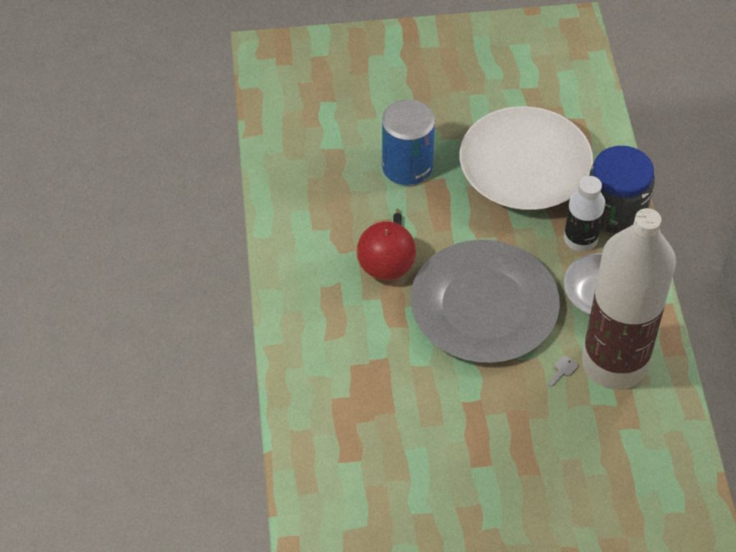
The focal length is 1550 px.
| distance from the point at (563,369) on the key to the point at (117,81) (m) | 1.7 |
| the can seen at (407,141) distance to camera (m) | 2.1 |
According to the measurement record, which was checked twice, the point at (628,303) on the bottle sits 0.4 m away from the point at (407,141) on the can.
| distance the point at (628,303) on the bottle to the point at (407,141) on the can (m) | 0.4 |
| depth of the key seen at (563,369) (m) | 1.9 |
